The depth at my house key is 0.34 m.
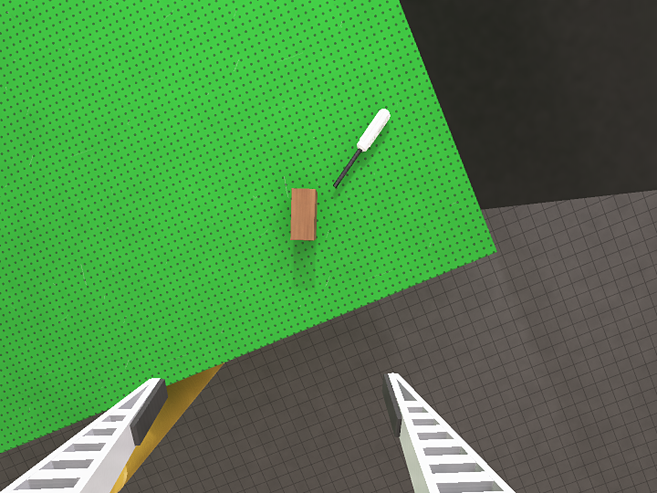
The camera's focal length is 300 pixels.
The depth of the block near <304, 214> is 0.411 m.
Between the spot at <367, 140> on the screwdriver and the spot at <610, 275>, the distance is 1.16 m.
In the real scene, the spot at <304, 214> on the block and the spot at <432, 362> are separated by 0.932 m, point to point.
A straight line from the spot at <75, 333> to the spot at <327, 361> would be 0.8 m long.
